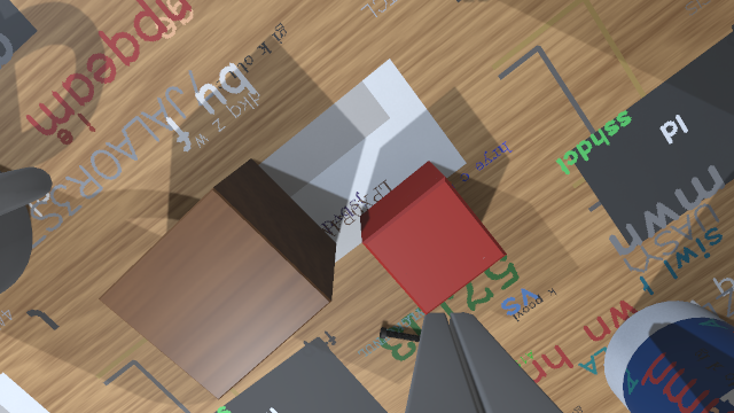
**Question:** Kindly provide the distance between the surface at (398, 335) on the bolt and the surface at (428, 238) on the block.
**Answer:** 6.2 centimetres

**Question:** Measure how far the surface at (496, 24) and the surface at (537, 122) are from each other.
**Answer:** 4 centimetres

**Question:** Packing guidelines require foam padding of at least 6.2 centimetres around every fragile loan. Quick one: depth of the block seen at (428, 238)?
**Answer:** 15.6 centimetres

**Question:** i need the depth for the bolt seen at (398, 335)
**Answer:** 19.9 centimetres

